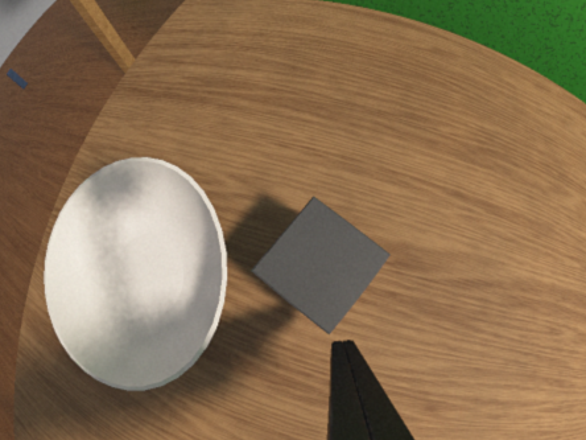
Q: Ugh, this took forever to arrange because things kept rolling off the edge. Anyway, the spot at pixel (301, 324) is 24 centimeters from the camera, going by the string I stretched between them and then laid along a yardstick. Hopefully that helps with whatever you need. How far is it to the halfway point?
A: 12 centimeters
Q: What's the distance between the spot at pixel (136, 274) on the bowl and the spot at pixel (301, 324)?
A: 17.3 centimeters
